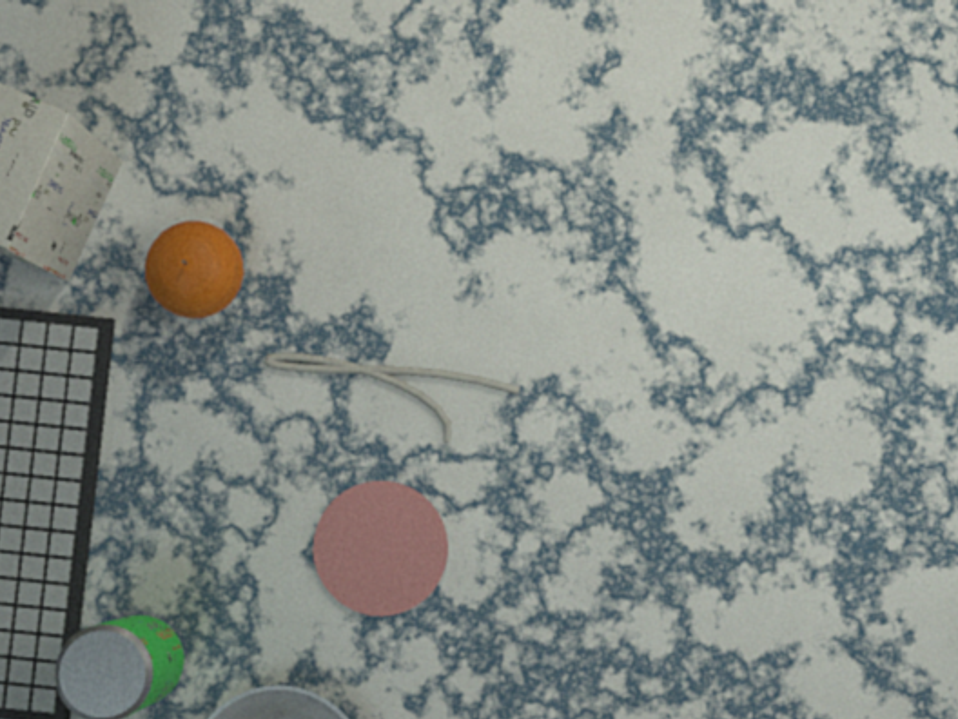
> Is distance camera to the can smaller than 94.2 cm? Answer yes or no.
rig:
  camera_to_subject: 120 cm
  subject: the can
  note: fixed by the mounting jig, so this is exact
No.
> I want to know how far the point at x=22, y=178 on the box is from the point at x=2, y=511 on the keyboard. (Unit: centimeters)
Around 26.8 cm.
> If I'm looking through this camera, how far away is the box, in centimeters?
Around 117.6 cm.
